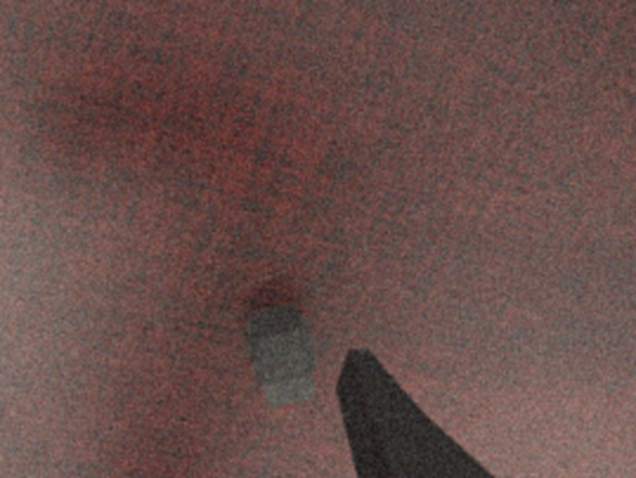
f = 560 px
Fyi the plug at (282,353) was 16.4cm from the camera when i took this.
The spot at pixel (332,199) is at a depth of 15.8cm.
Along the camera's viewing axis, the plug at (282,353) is 16.4cm out.
